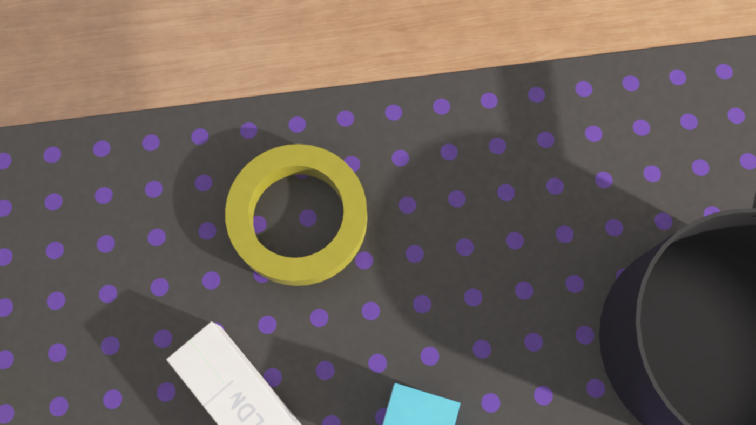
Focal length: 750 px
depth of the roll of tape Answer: 23.9 inches
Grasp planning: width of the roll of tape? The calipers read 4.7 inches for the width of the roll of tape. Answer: 4.7 inches
